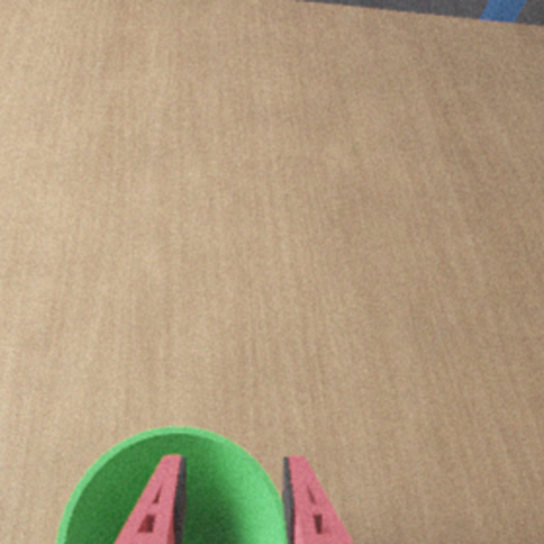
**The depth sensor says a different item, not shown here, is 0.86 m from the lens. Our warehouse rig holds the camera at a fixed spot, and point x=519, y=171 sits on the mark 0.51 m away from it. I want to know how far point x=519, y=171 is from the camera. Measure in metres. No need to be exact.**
0.51 m

